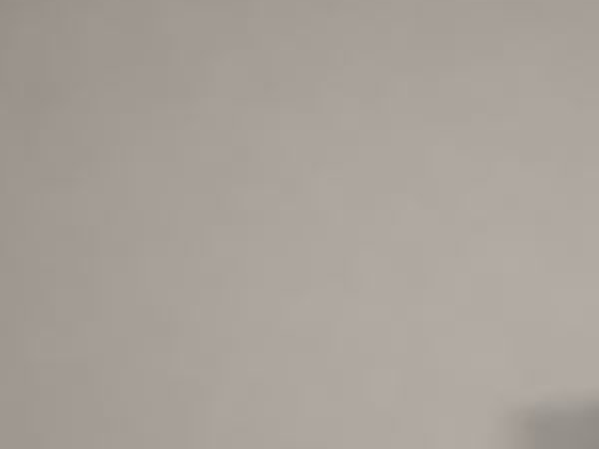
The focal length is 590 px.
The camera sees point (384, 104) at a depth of 0.286 m.
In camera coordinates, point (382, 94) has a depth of 0.285 m.
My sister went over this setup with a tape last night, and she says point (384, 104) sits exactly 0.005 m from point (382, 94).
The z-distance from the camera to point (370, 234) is 0.311 m.
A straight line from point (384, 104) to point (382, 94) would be 0.005 m long.
